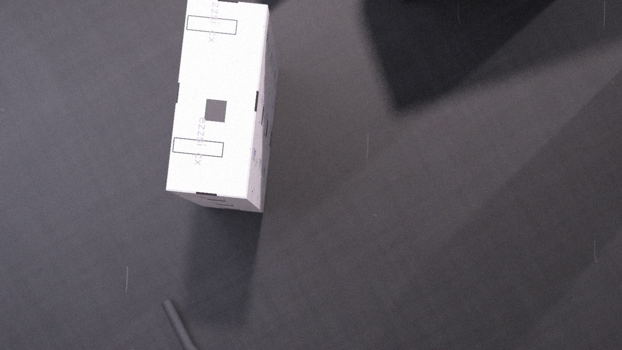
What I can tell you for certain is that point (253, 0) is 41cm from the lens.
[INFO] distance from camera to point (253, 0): 41cm
